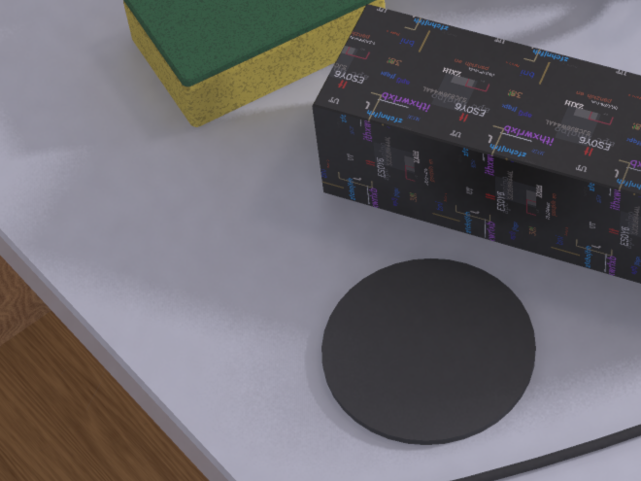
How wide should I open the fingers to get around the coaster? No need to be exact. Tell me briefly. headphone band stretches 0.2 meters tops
Approximately 0.1 meters.

